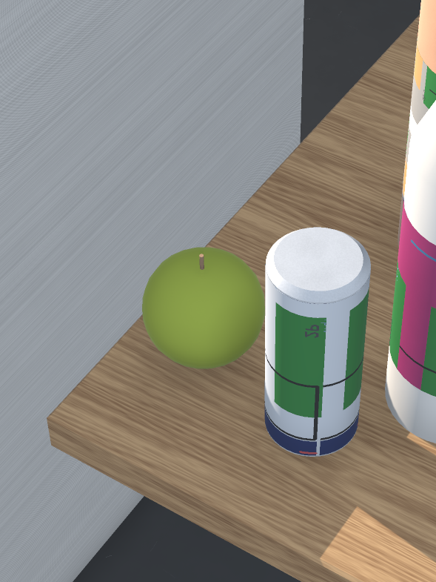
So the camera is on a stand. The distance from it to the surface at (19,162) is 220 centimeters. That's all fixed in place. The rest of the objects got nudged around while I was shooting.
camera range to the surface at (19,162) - 220 centimeters.
